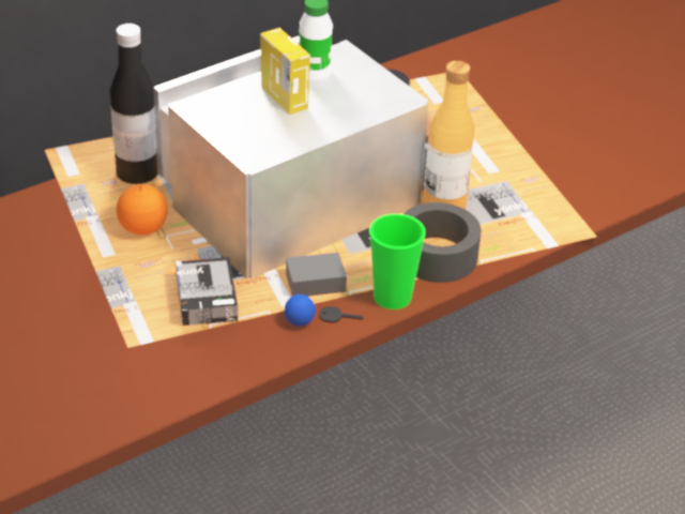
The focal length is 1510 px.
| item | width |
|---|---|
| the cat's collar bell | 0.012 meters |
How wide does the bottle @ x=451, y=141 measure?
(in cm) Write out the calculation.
Depth ≈ 198.7 cm
Endpoints: (430, 131), (473, 136)
Span in the image = sqrt((473 - 430)^2 + (136 - 131)^2) = 43 px
True span = depth * span in the image / focal length = 198.7 * 43 / 1510 = 5.7 cm
